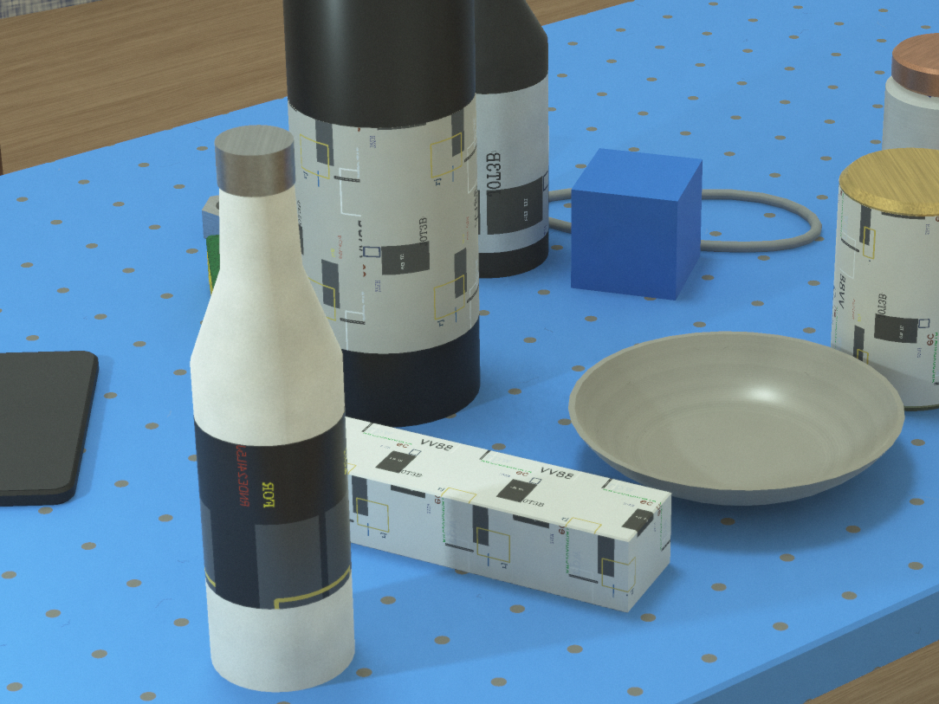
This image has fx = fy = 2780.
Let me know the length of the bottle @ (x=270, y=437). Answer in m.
0.236m
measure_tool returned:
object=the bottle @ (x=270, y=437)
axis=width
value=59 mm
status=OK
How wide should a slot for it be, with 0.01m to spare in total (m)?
0.069m
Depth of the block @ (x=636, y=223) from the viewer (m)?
1.436m
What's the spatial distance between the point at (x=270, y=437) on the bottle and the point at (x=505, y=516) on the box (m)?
0.149m
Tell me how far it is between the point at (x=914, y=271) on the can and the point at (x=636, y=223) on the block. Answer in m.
0.186m
